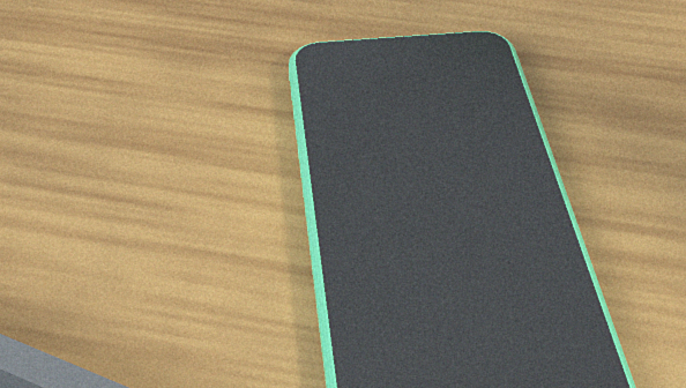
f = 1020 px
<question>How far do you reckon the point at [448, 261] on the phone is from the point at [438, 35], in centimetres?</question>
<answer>8.9 centimeters</answer>
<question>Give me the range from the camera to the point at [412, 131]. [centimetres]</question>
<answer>28.2 centimeters</answer>
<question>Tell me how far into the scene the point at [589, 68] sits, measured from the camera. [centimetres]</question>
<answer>31.4 centimeters</answer>
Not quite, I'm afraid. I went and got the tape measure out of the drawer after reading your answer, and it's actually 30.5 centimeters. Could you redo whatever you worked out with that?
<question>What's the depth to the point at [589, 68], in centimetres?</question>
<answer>30.5 centimeters</answer>
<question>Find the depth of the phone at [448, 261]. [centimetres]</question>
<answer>24.3 centimeters</answer>
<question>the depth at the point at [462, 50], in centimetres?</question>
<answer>29.8 centimeters</answer>
